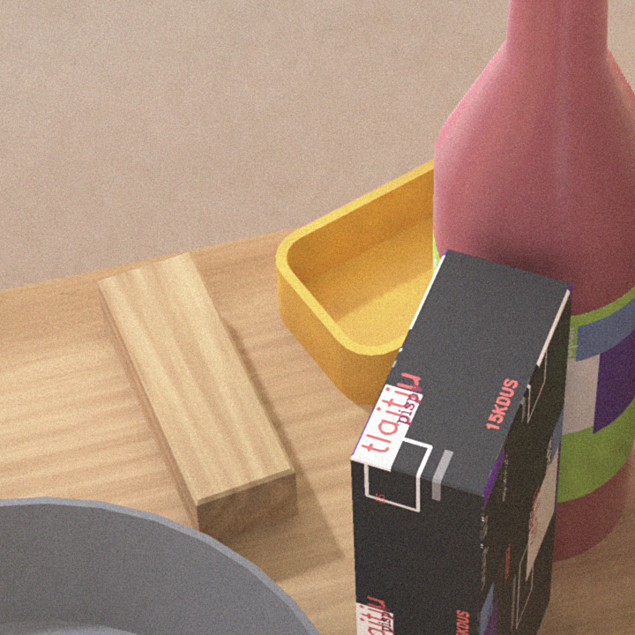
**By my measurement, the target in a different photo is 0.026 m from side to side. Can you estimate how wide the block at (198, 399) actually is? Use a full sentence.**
The block at (198, 399) has a width of 0.044 m.

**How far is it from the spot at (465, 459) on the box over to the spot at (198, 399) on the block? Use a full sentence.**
The distance from the spot at (465, 459) on the box to the spot at (198, 399) on the block is 0.233 m.

